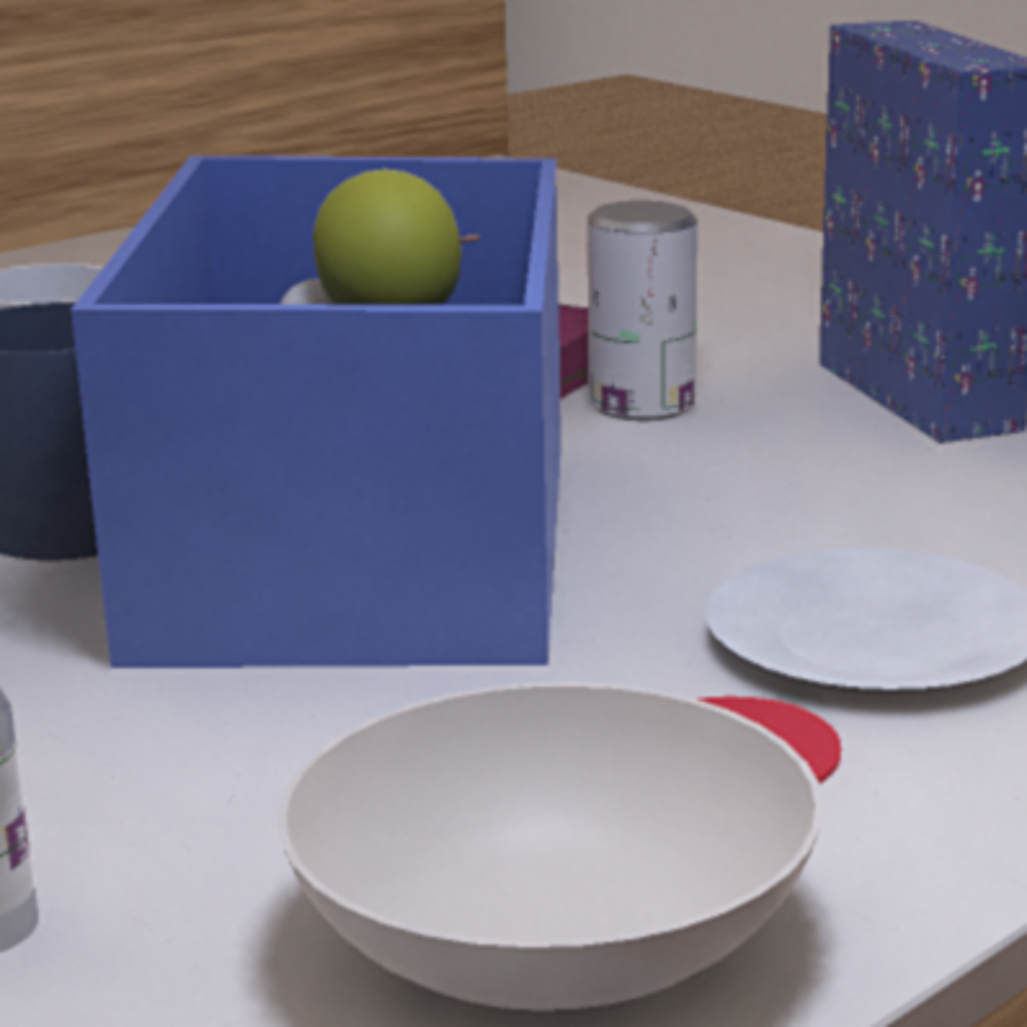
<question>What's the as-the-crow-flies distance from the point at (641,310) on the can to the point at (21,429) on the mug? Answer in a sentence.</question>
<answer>My estimate is 376 millimeters.</answer>
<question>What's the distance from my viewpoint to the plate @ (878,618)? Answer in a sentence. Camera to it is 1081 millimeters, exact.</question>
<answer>It's 1081 millimeters away.</answer>
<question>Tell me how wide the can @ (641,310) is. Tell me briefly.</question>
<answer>63 millimeters</answer>
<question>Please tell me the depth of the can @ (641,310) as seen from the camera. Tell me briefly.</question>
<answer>1318 millimeters from the camera.</answer>
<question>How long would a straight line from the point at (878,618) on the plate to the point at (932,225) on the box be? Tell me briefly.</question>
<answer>Straight line: 314 millimeters.</answer>
